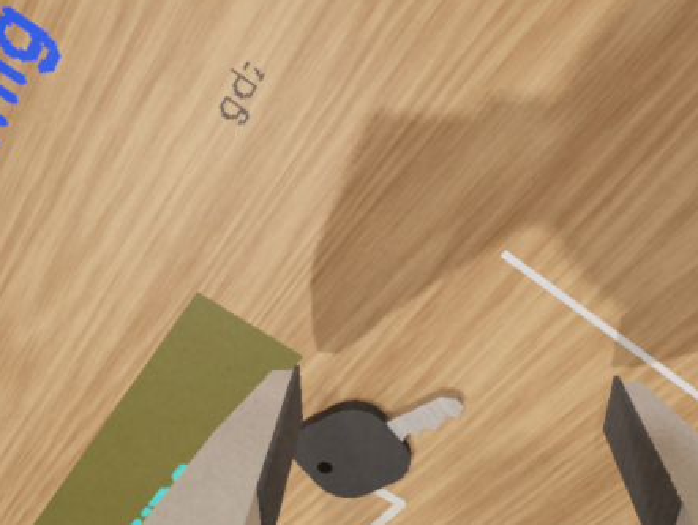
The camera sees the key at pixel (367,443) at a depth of 14.6 centimeters.
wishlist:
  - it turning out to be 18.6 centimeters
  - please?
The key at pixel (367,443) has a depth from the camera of 14.6 centimeters.
